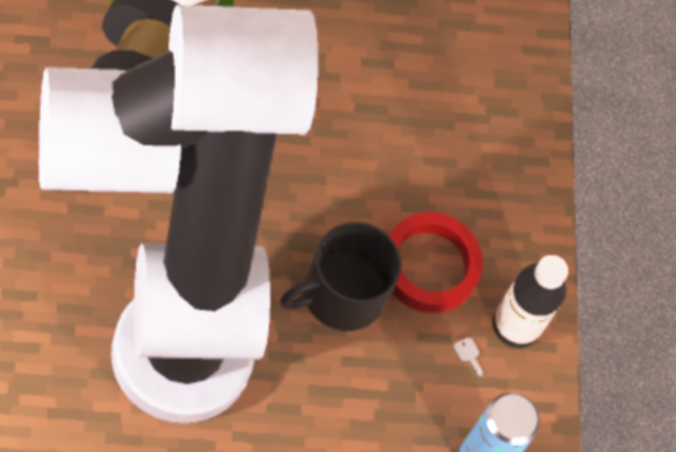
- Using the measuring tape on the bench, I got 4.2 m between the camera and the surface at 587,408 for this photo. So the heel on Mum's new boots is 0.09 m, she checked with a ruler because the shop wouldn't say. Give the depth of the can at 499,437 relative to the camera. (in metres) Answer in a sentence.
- The can at 499,437 has a depth from the camera of 2.92 m.
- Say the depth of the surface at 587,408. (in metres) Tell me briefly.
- The depth at the surface at 587,408 is 4.2 m.
